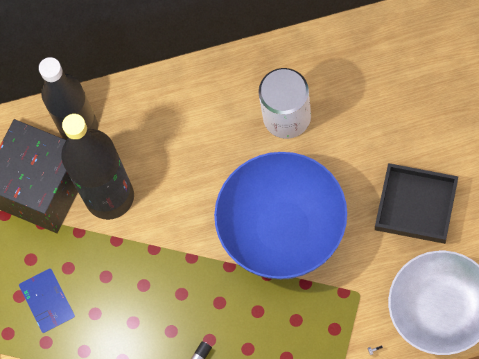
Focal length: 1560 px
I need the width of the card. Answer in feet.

0.2 ft

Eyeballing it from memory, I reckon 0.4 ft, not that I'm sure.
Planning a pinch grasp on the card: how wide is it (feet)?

0.2 ft

